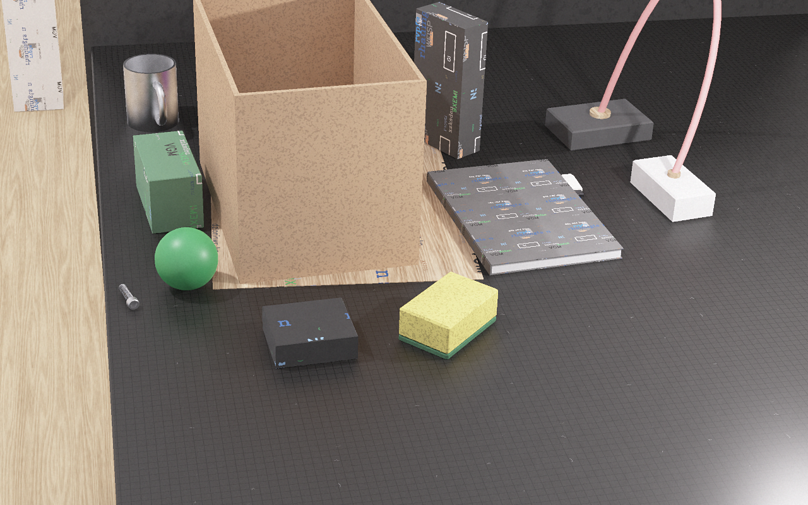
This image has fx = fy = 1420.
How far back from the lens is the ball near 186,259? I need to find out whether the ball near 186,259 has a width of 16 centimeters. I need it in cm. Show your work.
True size ≈ 6.5 cm
Opposite edges: (154, 258), (218, 258)
Apparent size = 218 − 154 = 64 px
Depth = focal length × true size ÷ apparent size = 1420 × 6.5 ÷ 64 = 144.2 cm
